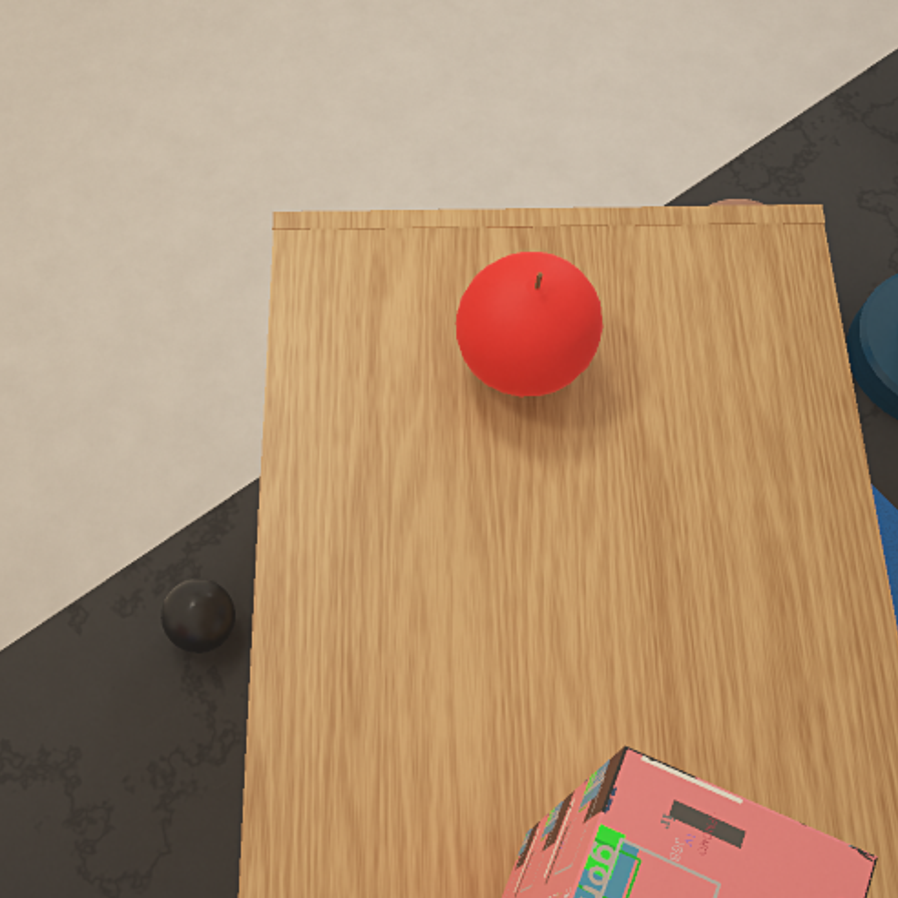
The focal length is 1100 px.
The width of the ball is 2.1 inches.
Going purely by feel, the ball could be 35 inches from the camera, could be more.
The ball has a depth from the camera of 31.9 inches.
